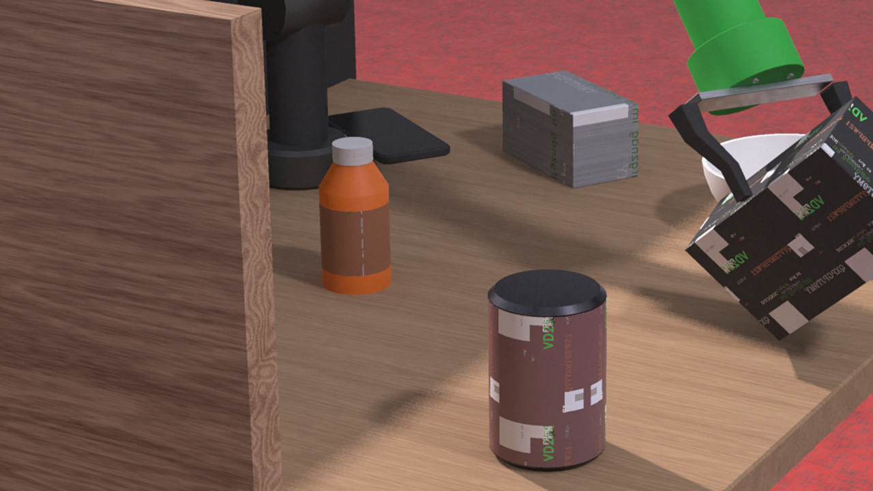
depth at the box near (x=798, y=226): 1.56 m.
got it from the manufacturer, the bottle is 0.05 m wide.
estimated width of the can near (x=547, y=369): 0.07 m.
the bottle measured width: 0.05 m.
